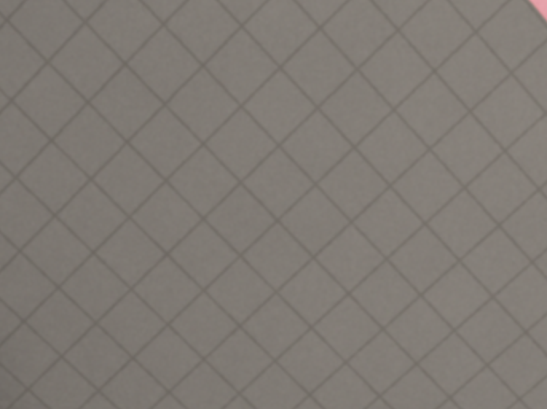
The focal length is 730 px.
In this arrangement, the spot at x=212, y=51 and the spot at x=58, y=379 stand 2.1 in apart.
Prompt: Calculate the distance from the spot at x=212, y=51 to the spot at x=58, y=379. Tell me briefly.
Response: 2.1 in, as you mentioned.

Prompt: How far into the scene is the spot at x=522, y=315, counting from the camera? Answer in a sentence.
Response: That's 4.2 in.

